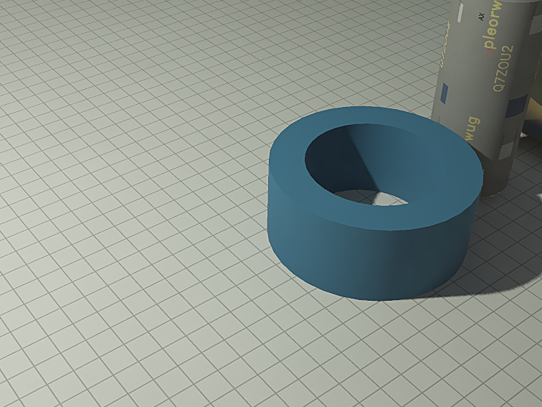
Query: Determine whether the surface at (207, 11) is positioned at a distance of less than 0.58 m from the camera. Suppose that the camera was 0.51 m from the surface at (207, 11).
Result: Yep
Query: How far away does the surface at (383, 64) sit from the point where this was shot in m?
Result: 0.458
